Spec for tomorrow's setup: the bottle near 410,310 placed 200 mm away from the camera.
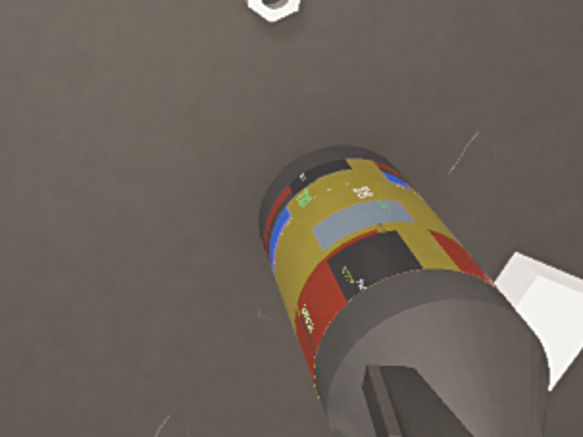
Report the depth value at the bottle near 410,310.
Approximately 237 mm
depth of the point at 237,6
Approximately 306 mm
